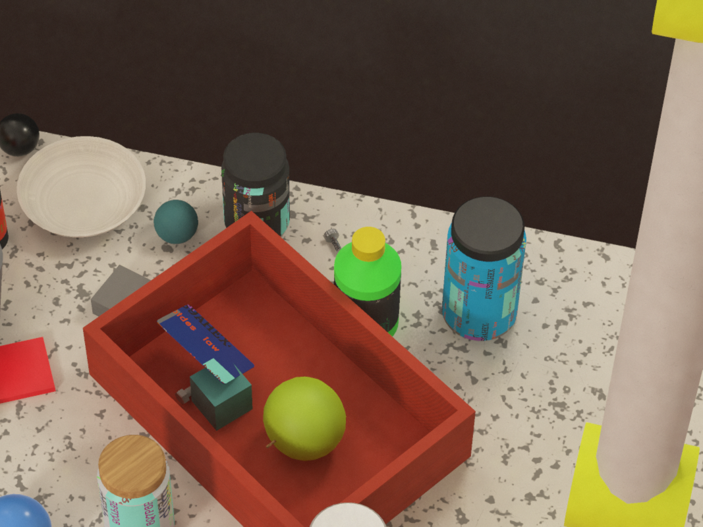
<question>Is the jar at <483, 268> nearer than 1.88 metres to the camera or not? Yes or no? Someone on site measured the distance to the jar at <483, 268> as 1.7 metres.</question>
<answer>Yes.</answer>
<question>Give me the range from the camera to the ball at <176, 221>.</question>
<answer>It's 1.81 metres away.</answer>
